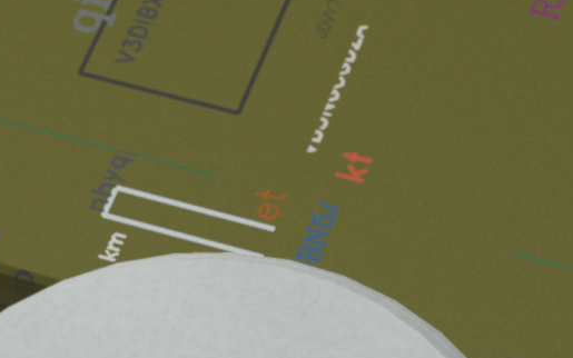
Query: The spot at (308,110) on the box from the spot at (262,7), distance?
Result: approximately 1.7 centimeters
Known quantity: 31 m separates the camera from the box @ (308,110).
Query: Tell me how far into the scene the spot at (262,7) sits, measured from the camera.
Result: approximately 32.2 centimeters
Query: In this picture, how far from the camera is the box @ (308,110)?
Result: About 31.3 centimeters, going by the photo. Is 31 m a typo?
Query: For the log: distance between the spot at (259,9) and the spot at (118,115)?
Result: approximately 2.3 centimeters
